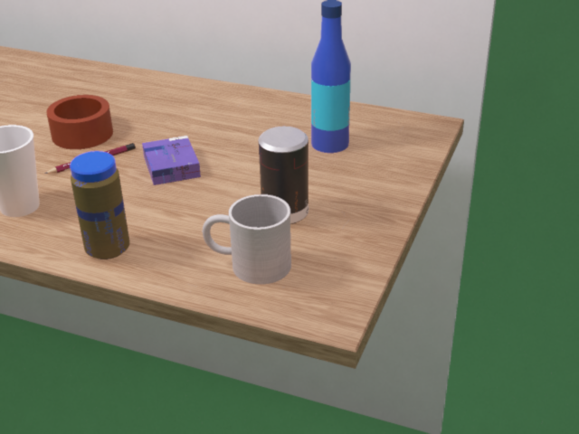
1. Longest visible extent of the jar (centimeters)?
Approximately 14 centimeters.
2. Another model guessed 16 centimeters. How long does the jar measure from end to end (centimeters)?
Around 14 centimeters, longest side.
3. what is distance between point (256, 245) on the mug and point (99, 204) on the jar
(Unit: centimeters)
I'd say 20 centimeters.
